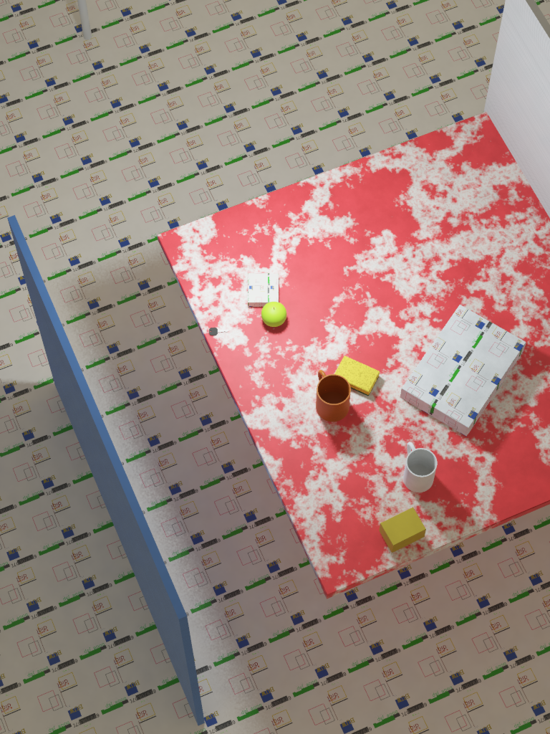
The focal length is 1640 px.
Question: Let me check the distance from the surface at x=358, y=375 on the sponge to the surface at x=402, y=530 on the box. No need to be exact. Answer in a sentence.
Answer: Measured in 3D, the distance from the surface at x=358, y=375 on the sponge to the surface at x=402, y=530 on the box is 0.4 metres.

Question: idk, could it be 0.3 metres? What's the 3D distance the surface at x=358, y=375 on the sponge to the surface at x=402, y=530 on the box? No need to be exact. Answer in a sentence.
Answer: A straight line from the surface at x=358, y=375 on the sponge to the surface at x=402, y=530 on the box would be 0.4 metres long.

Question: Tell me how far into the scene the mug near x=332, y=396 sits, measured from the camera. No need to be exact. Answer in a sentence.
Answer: The depth at the mug near x=332, y=396 is 4.2 metres.

